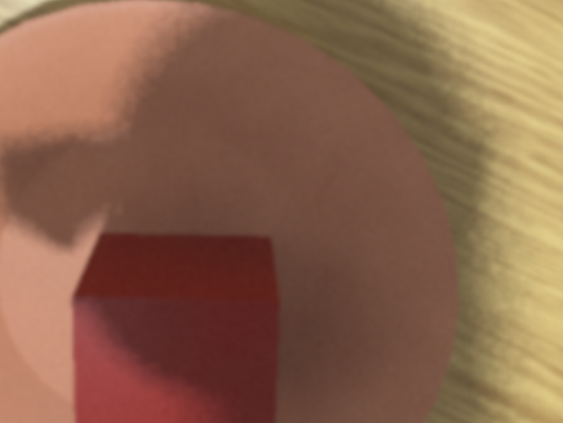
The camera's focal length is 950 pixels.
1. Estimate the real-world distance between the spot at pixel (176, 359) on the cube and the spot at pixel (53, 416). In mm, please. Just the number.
71
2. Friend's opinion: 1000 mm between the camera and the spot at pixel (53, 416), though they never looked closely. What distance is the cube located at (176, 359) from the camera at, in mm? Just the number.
218
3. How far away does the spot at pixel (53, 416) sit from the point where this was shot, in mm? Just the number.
271
